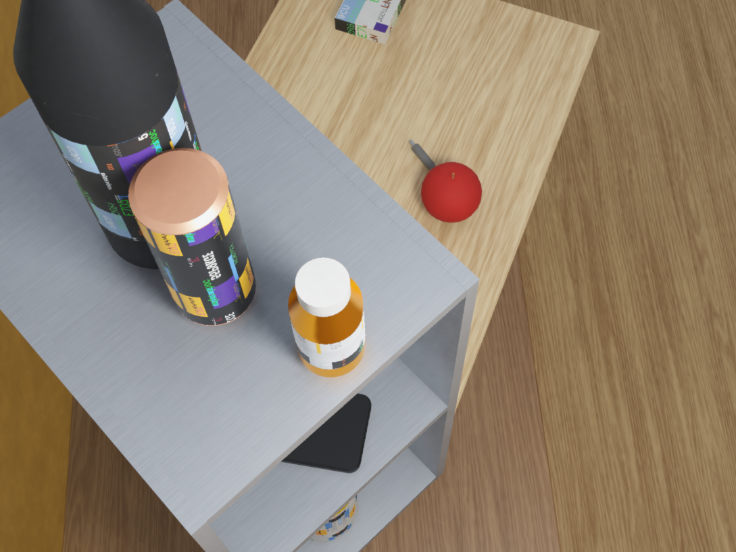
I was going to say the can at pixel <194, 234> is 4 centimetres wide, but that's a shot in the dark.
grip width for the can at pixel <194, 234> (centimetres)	5.1
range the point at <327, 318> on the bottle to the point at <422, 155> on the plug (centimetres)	73.6
